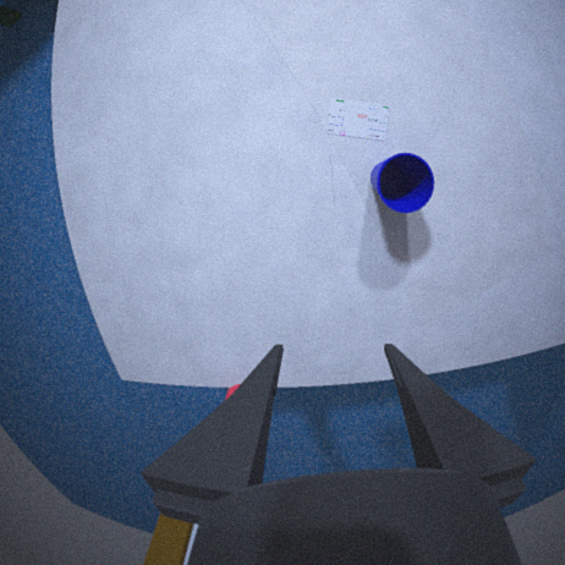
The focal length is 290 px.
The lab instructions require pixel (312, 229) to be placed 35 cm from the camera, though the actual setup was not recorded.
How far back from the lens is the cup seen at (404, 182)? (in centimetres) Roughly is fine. 38
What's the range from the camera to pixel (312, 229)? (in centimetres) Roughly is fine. 44
